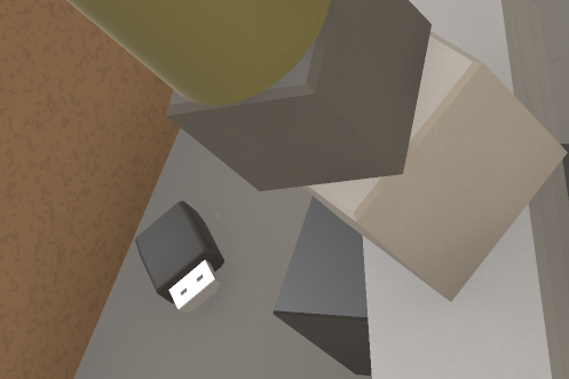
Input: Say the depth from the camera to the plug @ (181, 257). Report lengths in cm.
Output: Estimated at 53.5 centimetres.
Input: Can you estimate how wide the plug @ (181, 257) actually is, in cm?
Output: It measures about 2.2 centimetres.
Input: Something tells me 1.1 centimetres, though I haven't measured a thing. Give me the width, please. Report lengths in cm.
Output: My estimate is 2.2 centimetres.
